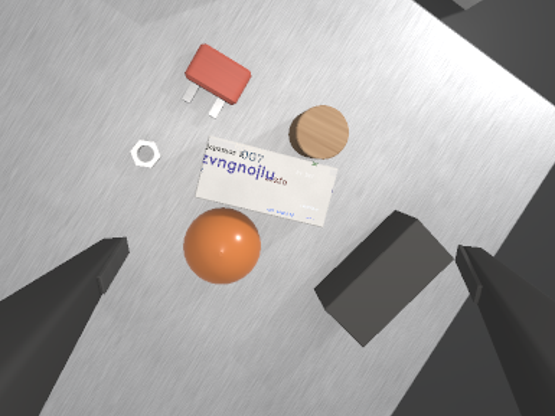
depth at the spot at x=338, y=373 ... 0.405 m
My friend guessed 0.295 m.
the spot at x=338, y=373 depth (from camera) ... 0.405 m
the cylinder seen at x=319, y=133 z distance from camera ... 0.326 m
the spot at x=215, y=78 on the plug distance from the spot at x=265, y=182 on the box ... 0.089 m
